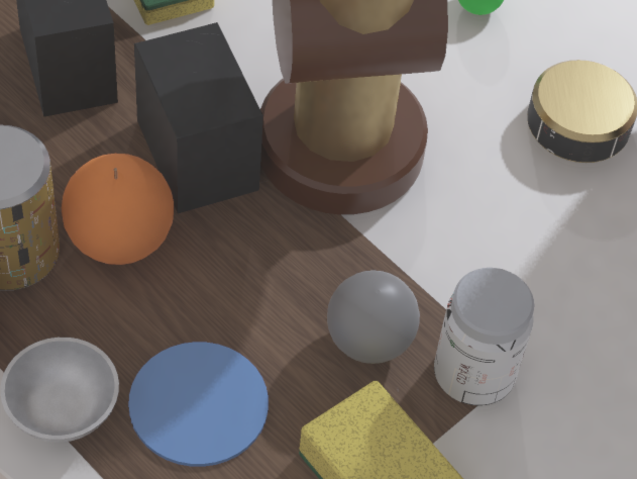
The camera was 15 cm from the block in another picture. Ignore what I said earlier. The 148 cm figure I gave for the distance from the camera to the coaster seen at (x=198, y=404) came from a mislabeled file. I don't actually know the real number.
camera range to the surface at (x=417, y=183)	132 cm
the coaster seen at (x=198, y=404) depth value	119 cm
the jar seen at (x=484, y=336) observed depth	113 cm
